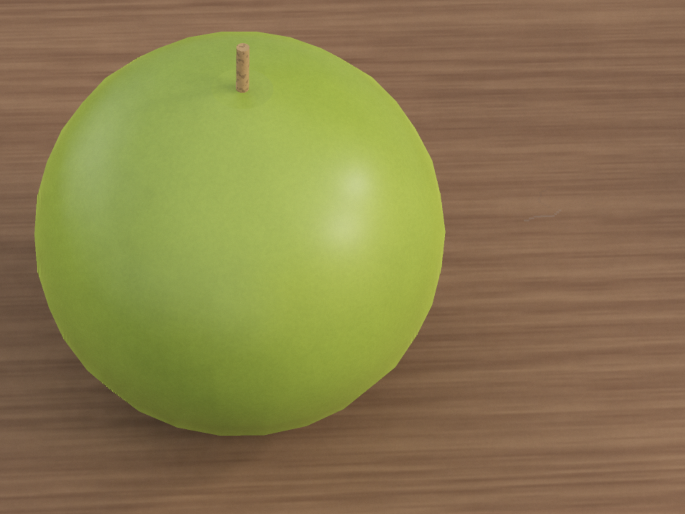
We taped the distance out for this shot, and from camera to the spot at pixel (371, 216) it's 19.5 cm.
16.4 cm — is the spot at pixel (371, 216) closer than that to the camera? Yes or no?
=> no
